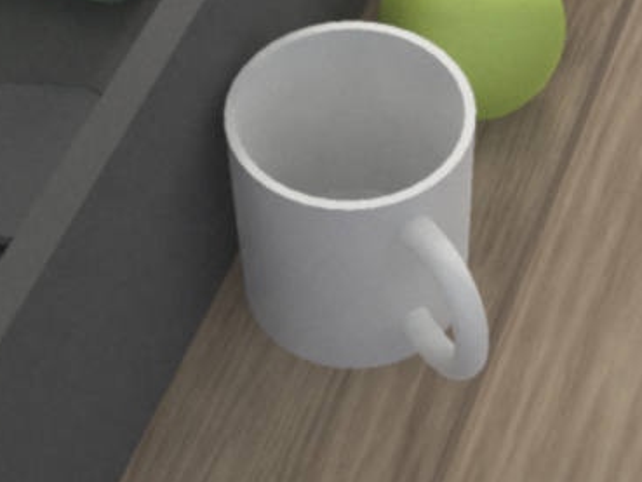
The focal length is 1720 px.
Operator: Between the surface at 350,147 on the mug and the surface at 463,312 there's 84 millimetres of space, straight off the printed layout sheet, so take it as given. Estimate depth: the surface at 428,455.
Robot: 421 millimetres
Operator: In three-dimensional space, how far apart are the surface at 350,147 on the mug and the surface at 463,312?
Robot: 84 millimetres
